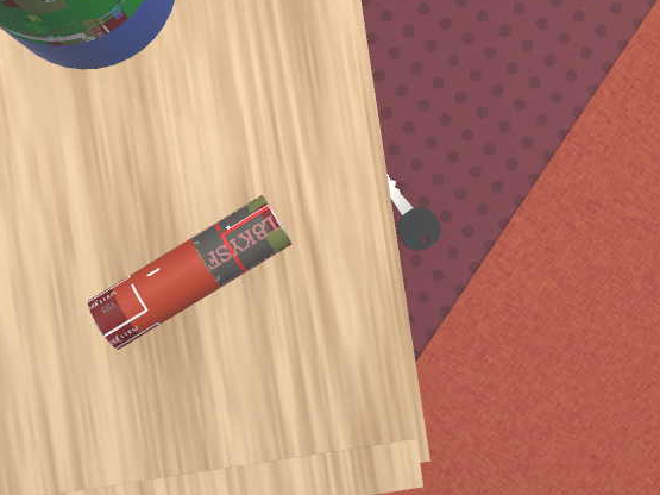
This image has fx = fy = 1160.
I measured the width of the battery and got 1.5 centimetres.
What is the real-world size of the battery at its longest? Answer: 5.5 centimetres end to end.
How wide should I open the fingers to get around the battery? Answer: 1.5 centimetres, going by the figure you gave.
